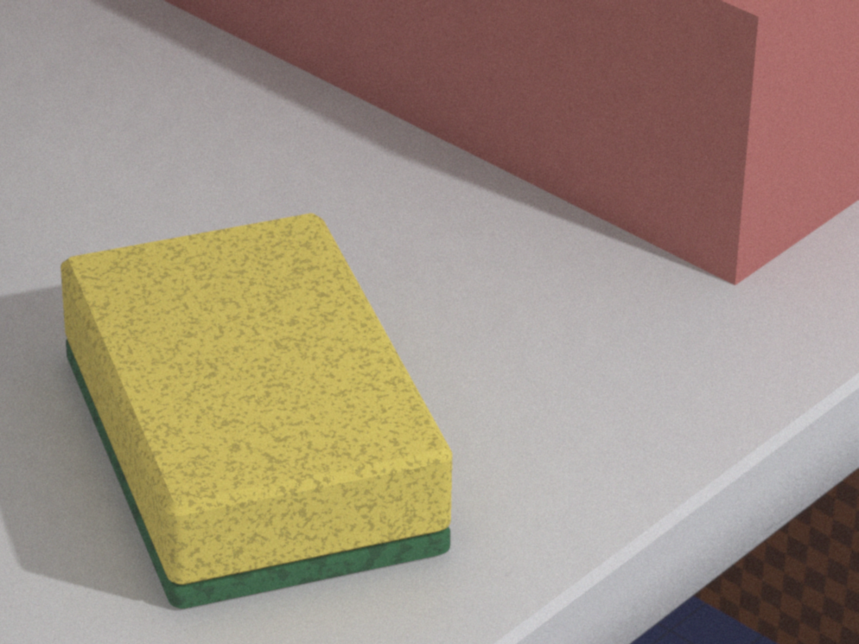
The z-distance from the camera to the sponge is 69 cm.
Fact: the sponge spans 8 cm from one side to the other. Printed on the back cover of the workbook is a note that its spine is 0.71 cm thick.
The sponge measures 8 cm across.
